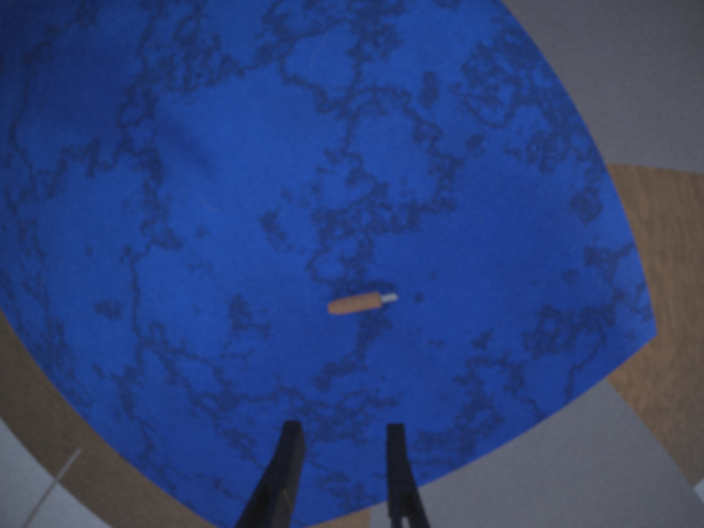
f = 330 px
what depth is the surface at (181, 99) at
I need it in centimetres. 18
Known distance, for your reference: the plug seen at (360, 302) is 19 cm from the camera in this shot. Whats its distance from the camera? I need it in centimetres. 19
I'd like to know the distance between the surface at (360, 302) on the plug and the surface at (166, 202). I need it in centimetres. 14
